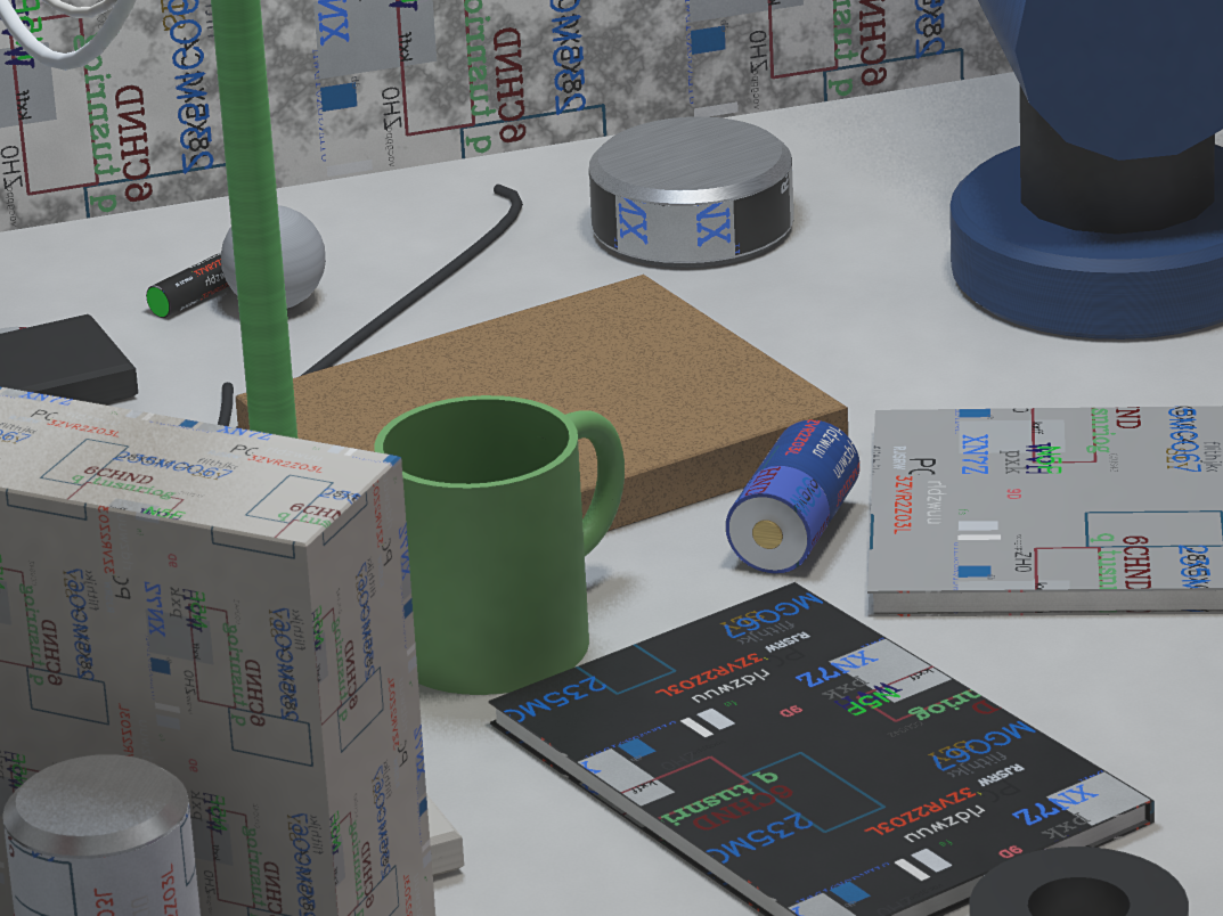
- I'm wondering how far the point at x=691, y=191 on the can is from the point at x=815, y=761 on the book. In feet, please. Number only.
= 1.4
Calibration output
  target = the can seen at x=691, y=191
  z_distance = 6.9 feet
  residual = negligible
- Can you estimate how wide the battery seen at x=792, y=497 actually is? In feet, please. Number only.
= 0.1
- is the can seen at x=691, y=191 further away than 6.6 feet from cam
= yes
